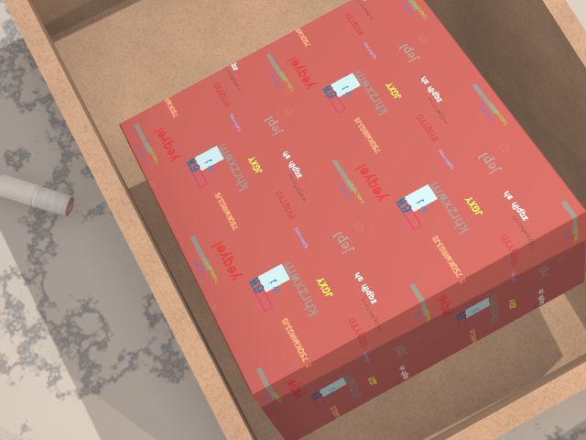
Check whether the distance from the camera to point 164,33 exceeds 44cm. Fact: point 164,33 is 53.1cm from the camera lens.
yes
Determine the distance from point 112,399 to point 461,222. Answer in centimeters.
19cm
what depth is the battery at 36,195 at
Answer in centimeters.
50.3cm from the camera.
